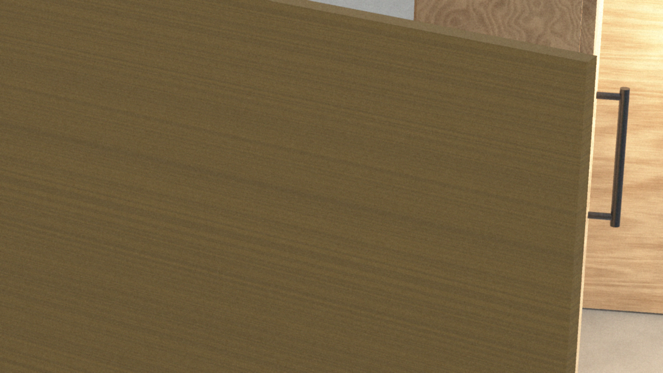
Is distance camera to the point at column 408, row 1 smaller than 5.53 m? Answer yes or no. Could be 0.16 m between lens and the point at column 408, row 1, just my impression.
no
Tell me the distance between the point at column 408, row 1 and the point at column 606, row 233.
about 4.18 m
